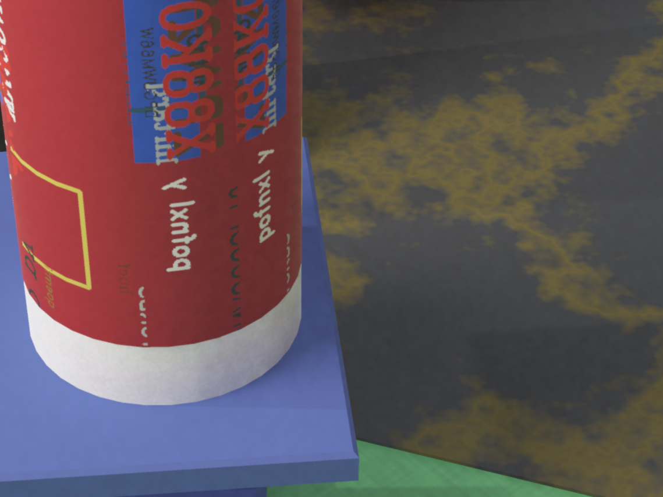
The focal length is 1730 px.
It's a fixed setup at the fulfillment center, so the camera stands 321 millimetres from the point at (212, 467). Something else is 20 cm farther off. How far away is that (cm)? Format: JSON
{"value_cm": 52.1}
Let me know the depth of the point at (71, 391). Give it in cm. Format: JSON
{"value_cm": 33.5}
